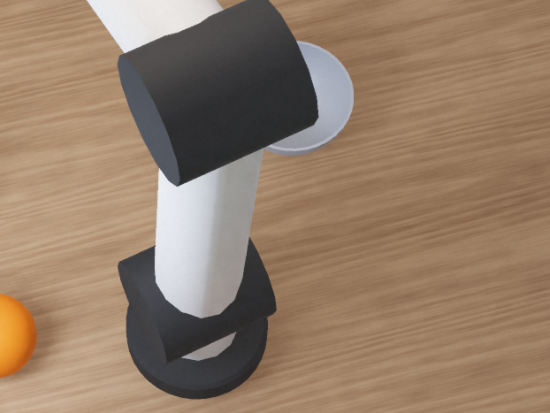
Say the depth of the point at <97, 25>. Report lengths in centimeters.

235 cm

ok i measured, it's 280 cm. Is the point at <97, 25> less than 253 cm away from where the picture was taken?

no

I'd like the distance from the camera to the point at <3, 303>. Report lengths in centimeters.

255 cm

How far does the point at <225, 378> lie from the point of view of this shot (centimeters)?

256 cm

